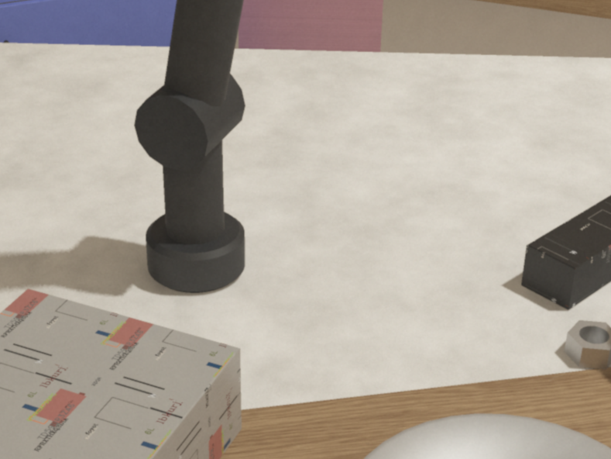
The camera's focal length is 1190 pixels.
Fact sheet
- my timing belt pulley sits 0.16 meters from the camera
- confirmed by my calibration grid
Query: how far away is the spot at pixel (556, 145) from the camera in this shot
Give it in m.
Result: 1.09
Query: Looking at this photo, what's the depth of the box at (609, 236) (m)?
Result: 0.88
